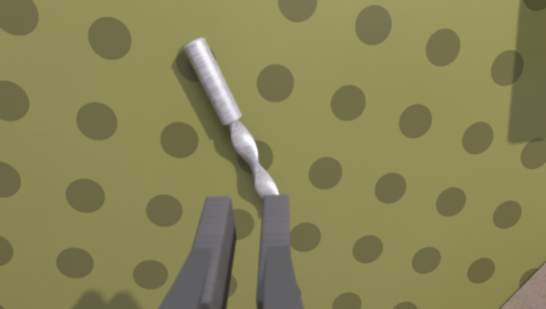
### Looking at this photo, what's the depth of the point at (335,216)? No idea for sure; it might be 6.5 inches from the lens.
6.2 inches

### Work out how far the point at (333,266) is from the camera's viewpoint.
6.5 inches

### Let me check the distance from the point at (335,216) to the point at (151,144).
3.2 inches

